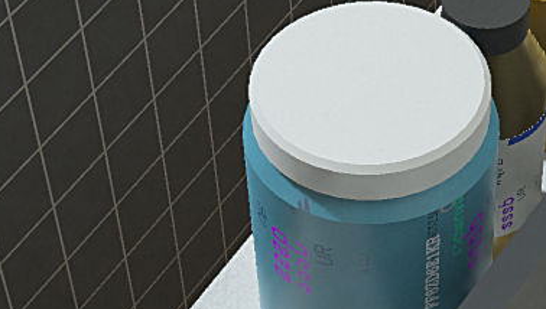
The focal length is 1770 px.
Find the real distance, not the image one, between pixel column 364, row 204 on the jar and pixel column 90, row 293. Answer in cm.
Approximately 79 centimetres
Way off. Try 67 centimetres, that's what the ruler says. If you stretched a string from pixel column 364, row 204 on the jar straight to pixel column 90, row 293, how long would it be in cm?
67 centimetres
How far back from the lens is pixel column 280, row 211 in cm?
Approximately 45 centimetres
